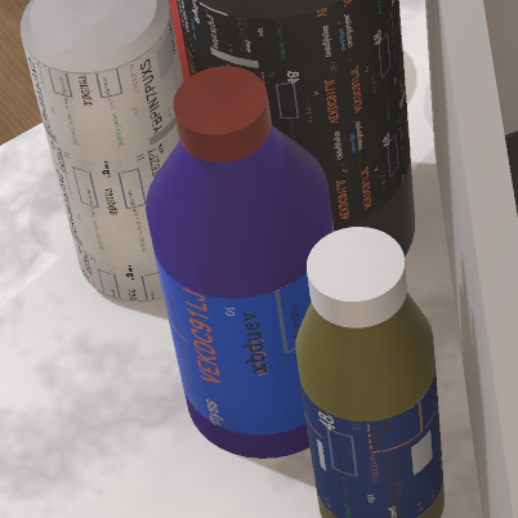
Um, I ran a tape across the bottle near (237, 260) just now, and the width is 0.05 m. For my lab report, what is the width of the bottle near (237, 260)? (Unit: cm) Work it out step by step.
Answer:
Real span = 5.0 cm, as given
There's nothing to calculate: the width is 5.0 cm.
